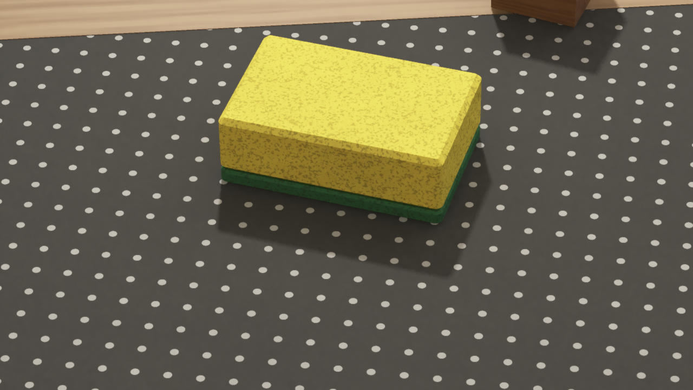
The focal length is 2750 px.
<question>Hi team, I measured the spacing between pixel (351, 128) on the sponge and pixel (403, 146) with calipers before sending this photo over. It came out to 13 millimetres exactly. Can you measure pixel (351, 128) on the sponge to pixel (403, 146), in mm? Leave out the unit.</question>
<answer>13</answer>
